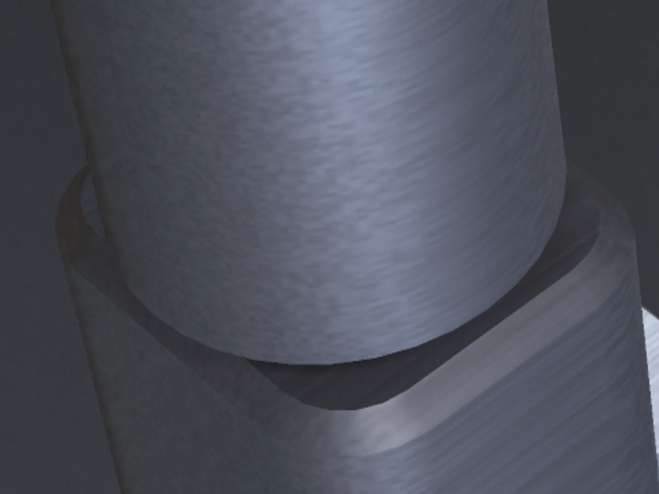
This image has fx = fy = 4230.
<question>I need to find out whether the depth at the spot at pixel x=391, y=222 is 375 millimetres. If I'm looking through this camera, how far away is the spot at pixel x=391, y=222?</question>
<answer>397 millimetres.</answer>
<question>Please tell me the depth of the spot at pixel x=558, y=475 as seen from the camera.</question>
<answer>431 millimetres.</answer>
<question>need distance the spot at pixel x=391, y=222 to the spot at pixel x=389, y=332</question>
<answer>15 millimetres.</answer>
